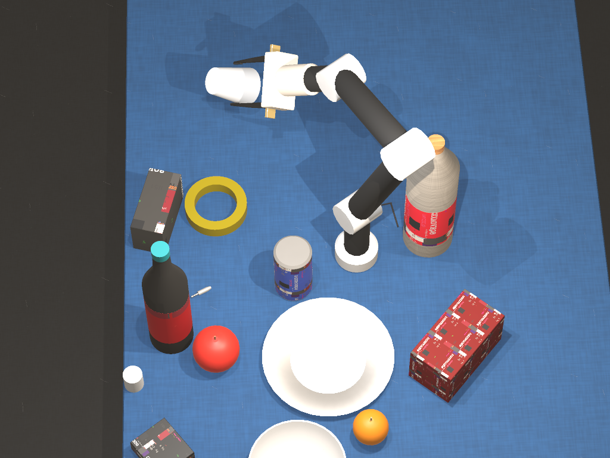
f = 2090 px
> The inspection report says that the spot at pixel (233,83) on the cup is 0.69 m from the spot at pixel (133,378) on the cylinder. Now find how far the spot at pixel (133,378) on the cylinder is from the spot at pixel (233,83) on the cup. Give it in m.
0.69 m, as you mentioned.
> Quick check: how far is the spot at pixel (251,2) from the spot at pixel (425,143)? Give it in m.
1.06 m
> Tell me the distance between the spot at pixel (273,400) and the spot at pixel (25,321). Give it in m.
I get 1.22 m.
